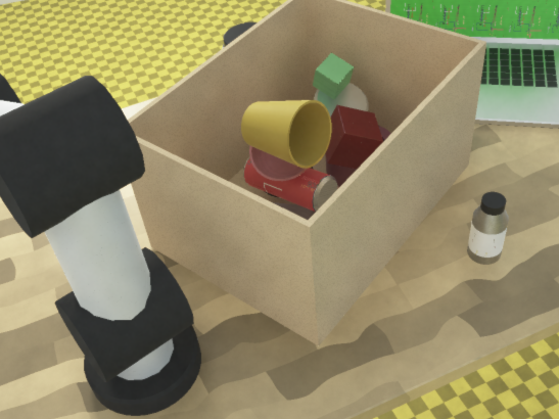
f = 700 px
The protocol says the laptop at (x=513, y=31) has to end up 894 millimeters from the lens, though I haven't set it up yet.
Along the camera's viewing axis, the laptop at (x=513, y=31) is 1280 millimeters out.
